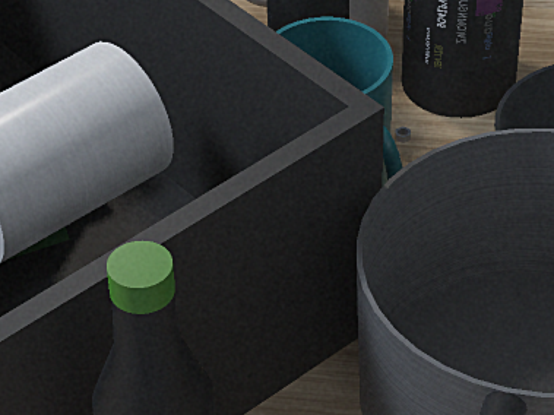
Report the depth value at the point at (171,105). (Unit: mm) 1191 mm.
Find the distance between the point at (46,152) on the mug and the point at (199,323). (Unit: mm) 123 mm.
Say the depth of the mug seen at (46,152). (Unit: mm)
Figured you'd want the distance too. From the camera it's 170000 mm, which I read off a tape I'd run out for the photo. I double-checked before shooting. Roughly 993 mm. The 170000 mm figure must have the wrong number or unit.
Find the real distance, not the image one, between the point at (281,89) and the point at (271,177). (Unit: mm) 98 mm.
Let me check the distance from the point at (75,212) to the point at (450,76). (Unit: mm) 336 mm.
